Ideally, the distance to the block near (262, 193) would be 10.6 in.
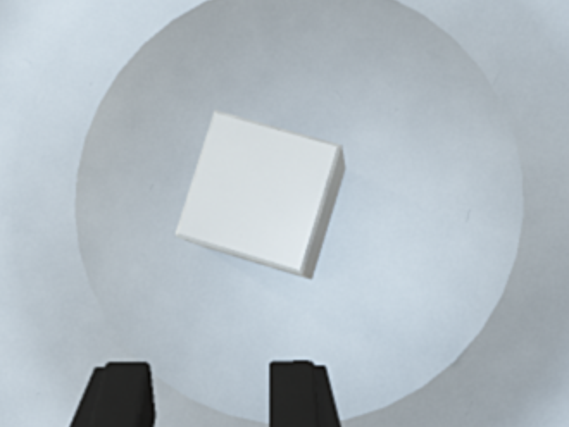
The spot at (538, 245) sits 9 in from the camera.
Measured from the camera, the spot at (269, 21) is 9.7 in away.
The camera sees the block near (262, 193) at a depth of 8.1 in.
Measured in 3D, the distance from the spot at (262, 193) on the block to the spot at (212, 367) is 2.4 in.
